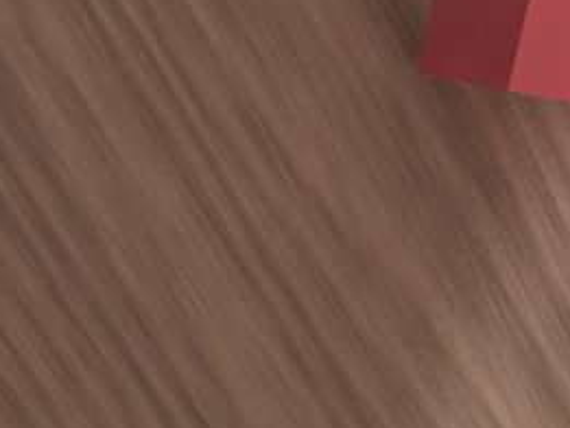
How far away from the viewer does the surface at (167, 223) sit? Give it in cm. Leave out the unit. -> 22.8
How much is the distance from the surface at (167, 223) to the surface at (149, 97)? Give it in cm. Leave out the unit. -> 3.6
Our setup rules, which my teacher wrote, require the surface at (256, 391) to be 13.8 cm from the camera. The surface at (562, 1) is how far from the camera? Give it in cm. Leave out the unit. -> 14.5
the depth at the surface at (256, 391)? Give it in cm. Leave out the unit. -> 24
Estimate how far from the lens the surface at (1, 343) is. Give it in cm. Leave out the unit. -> 23.2
